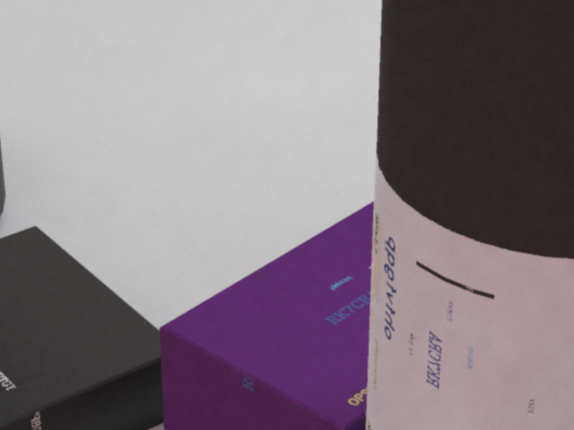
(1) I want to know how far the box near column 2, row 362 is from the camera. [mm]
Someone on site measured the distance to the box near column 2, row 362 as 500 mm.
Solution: 500
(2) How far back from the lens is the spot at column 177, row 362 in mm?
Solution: 459
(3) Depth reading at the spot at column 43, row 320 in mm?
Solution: 517
